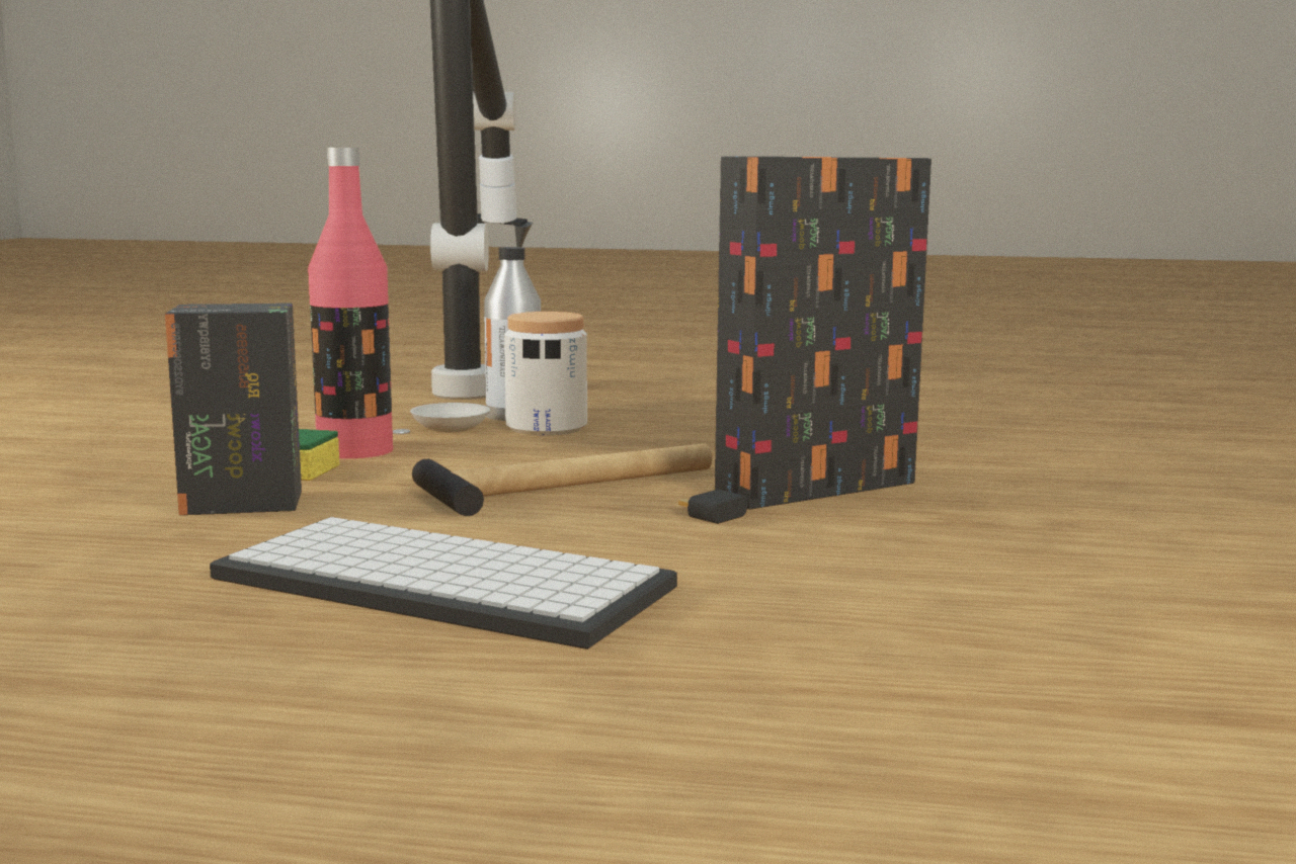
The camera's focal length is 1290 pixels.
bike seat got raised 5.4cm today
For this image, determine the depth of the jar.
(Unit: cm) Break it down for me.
Physical span ≈ 8.7 cm
Edges: (505, 373), (586, 373)
Span in the image = 586 − 505 = 81 px
Distance = focal length × physical span / span in the image = 1290 × 8.7 / 81 = 138.6 cm
